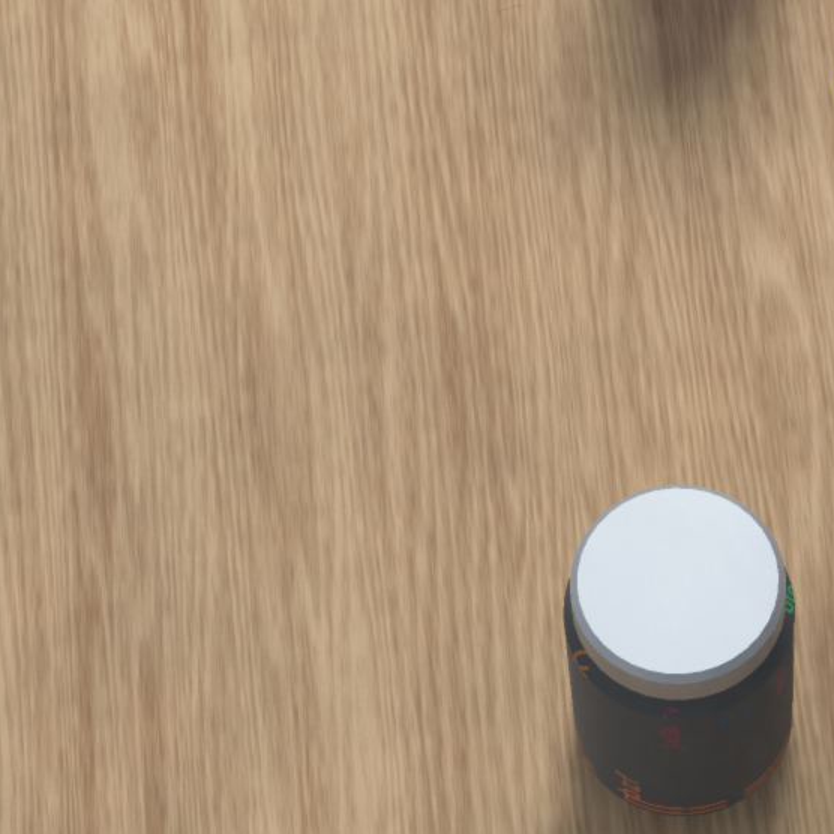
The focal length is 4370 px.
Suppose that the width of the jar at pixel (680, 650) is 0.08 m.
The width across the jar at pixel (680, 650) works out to 0.08 m.
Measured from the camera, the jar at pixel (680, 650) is 1.53 m away.
